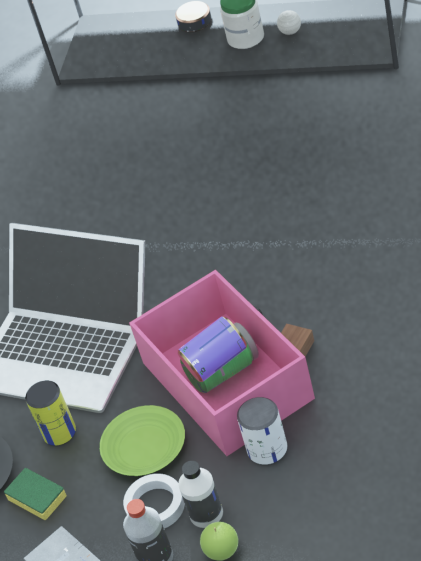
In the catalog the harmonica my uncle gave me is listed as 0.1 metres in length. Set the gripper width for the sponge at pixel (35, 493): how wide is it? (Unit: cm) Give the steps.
Distance ≈ 269.1 cm
Edge pixels: (26, 509), (44, 477)
Size in pixels = √((44 − 26)² + (509 − 477)²) = 37 px
Focal length ≈ 1480 px
Actual size = distance × size in pixels ÷ focal length = 269.1 × 37 ÷ 1480 = 6.7 cm
